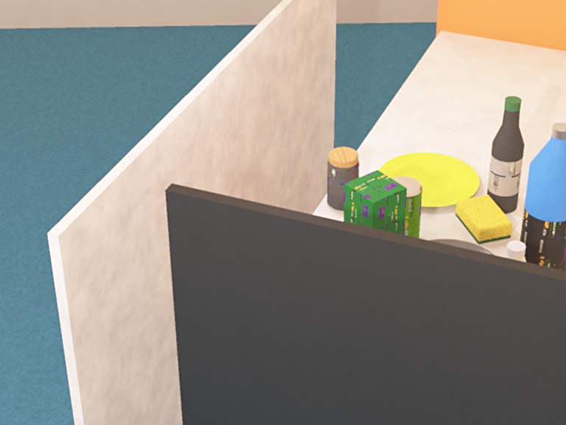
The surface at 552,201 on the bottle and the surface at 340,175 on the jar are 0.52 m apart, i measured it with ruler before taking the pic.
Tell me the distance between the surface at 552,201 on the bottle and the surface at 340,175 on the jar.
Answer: 0.52 m
